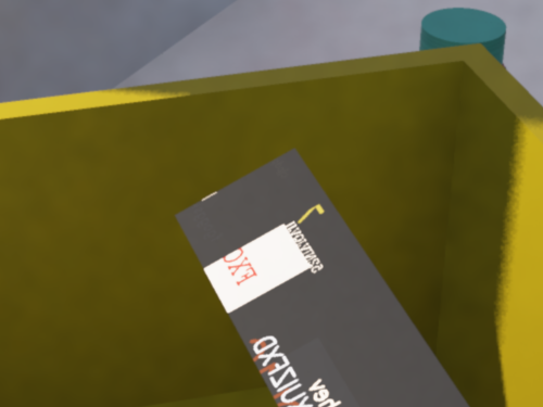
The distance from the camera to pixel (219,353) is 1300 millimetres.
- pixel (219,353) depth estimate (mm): 1300
